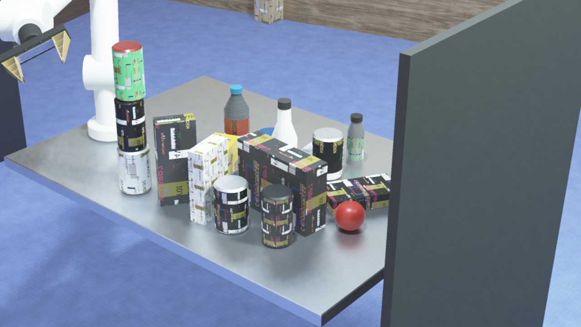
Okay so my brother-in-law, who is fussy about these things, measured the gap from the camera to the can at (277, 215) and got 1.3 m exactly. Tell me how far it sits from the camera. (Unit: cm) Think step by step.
Distance ≈ 130.0 cm, as given
There's nothing to calculate: the depth is 130.0 cm.
